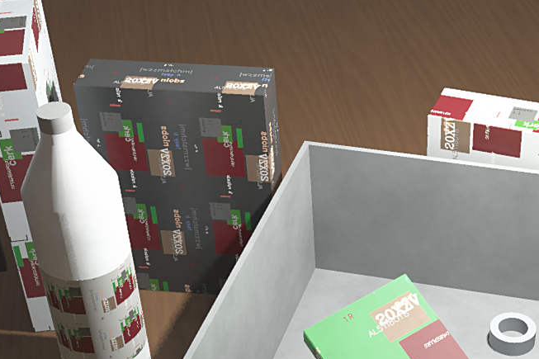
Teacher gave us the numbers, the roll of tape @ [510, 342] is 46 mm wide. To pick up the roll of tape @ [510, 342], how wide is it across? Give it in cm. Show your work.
Real size ≈ 4.6 cm (given)
No estimate is needed, so the answer is 4.6 cm.
